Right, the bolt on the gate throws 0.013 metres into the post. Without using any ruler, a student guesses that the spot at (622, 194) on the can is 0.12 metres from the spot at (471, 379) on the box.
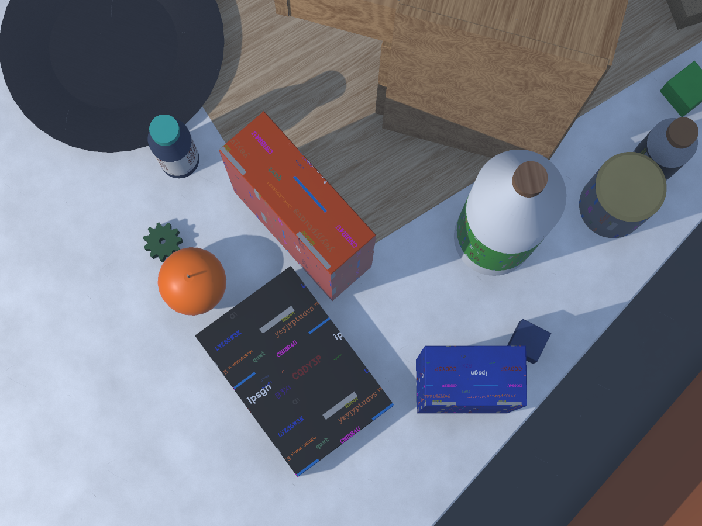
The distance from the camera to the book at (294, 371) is 1.5 metres.
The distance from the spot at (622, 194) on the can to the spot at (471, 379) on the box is 0.26 metres.
